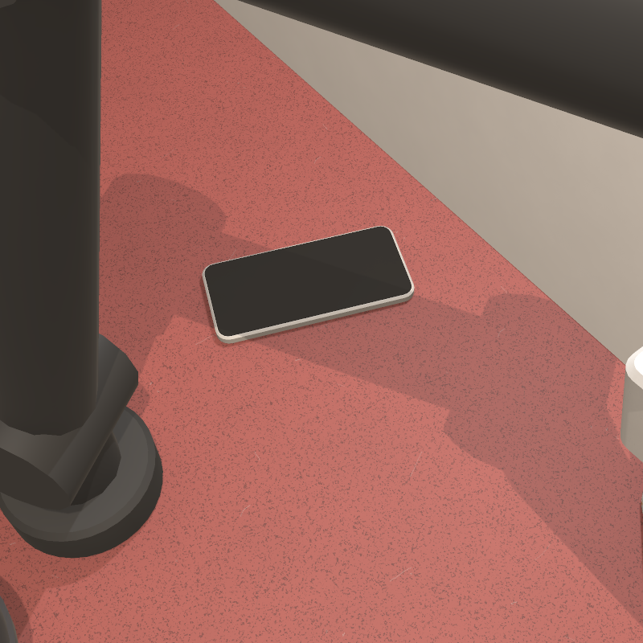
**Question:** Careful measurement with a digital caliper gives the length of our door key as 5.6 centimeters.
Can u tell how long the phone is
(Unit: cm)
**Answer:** approximately 15.3 centimeters

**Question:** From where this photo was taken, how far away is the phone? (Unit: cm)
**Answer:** approximately 73.2 centimeters

